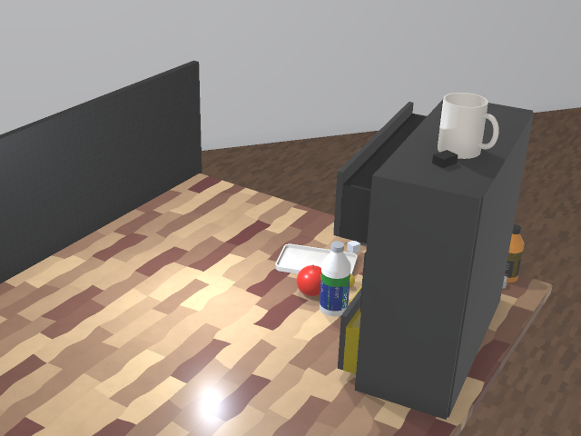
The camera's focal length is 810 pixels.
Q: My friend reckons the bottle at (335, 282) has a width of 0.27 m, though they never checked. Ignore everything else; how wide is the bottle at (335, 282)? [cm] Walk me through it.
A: Distance ≈ 187.8 cm
Endpoints: (321, 278), (349, 279)
Size in the image = sqrt((349 - 321)^2 + (279 - 278)^2) = 28 px
True size = distance * size in the image / focal length = 187.8 * 28 / 810 = 6.5 cm
